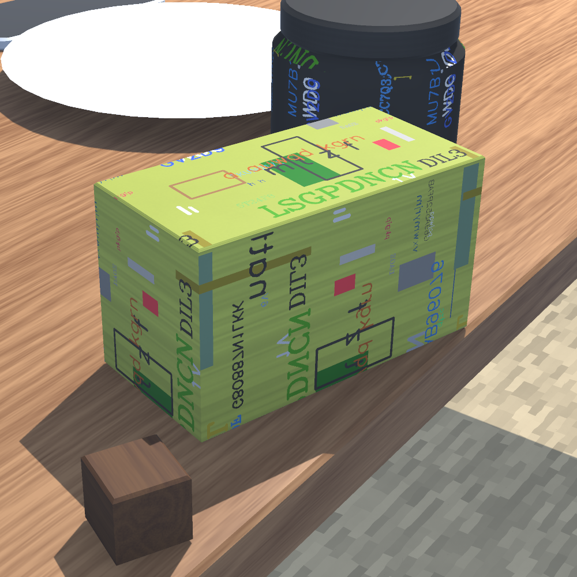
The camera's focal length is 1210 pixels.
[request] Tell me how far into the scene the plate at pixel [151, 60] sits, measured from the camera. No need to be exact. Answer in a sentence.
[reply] The plate at pixel [151, 60] is at a depth of 74 cm.
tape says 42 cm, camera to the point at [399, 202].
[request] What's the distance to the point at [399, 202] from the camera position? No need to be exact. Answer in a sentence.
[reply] Measured from the camera, the point at [399, 202] is 42 cm away.
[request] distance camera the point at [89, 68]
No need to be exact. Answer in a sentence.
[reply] The distance from the camera to the point at [89, 68] is 72 cm.
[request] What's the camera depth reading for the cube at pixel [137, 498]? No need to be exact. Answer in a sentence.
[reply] In camera coordinates, the cube at pixel [137, 498] has a depth of 34 cm.
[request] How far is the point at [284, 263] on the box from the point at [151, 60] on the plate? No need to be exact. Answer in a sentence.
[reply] Measured point to point, the point at [284, 263] on the box and the point at [151, 60] on the plate are 37 cm apart.
